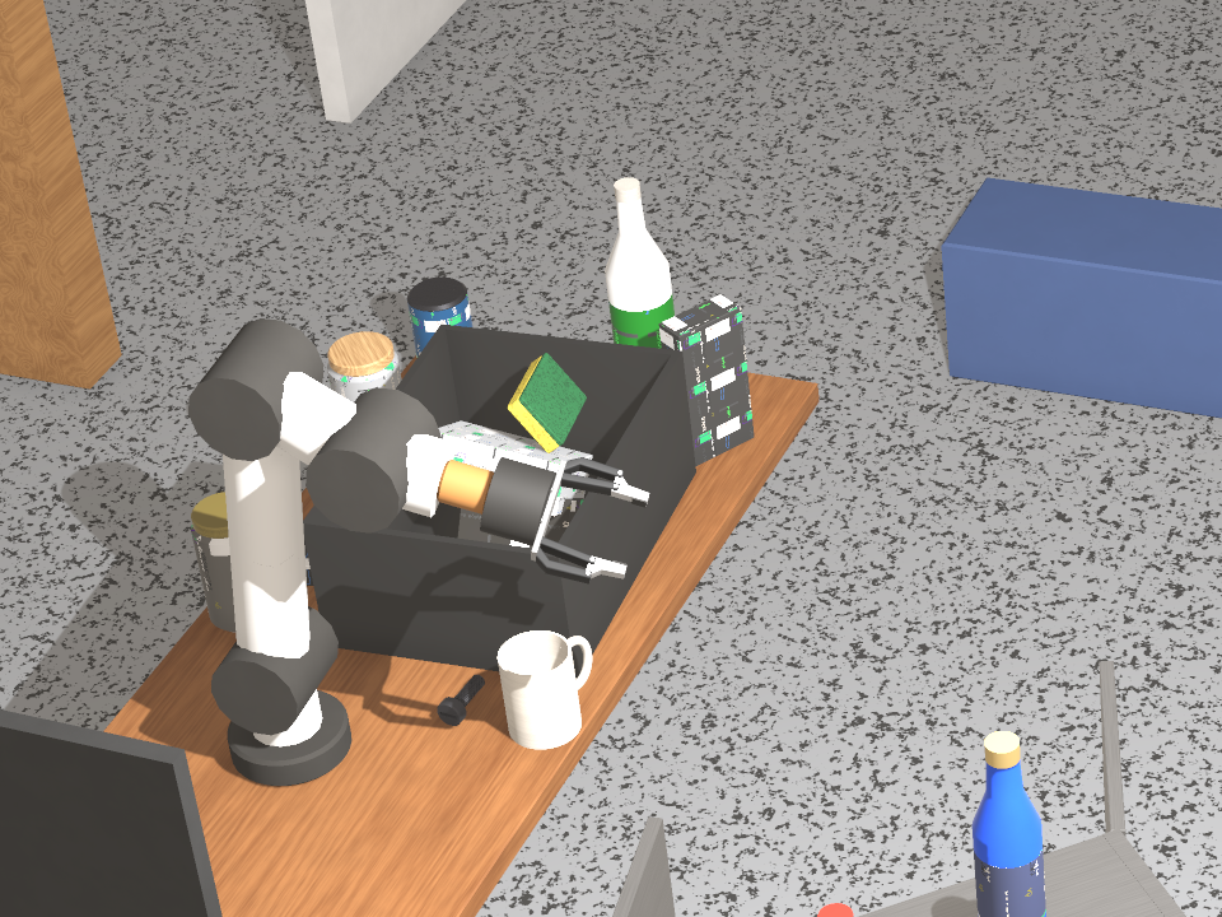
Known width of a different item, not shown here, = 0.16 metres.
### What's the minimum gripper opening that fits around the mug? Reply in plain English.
The mug measures 0.08 metres across.

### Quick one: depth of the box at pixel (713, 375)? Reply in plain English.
In camera coordinates, the box at pixel (713, 375) has a depth of 4.15 metres.

